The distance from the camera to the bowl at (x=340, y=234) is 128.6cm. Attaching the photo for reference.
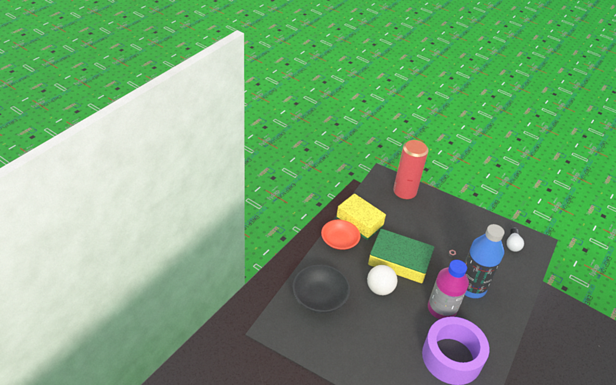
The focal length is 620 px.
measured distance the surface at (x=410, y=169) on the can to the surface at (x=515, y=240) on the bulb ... 25.8cm
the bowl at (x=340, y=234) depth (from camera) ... 128.6cm
